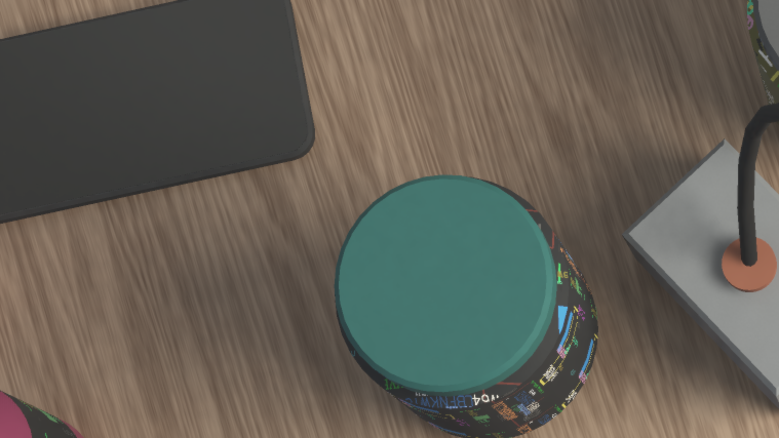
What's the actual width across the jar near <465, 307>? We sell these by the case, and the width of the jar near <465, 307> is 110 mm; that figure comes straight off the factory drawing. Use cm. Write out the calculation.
Actual size = 11.0 cm (your figure)
Answer: 11.0 cm
